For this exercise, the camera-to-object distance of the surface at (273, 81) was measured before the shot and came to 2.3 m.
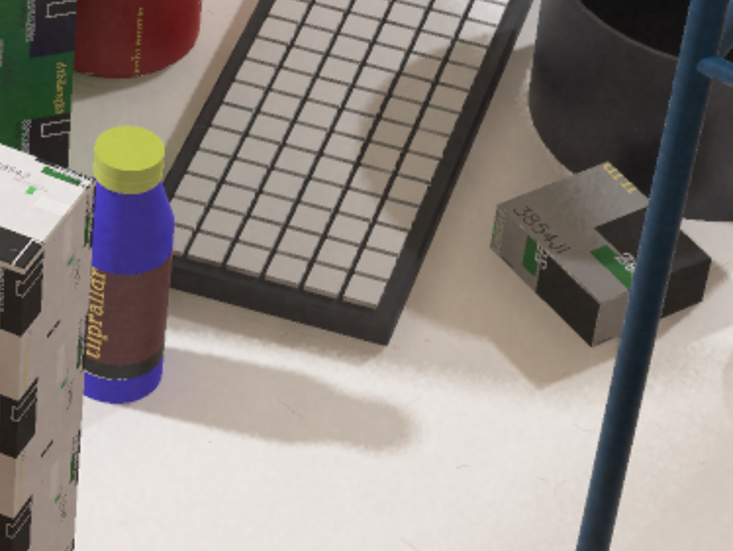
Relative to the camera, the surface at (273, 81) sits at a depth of 2.3 m.
